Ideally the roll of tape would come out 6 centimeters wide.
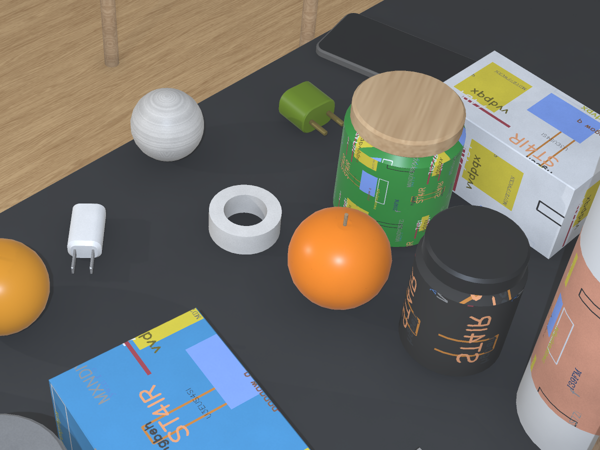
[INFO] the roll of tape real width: 5.2 centimeters
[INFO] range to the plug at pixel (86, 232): 73 centimeters
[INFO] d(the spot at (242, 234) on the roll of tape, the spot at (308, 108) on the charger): 14.5 centimeters
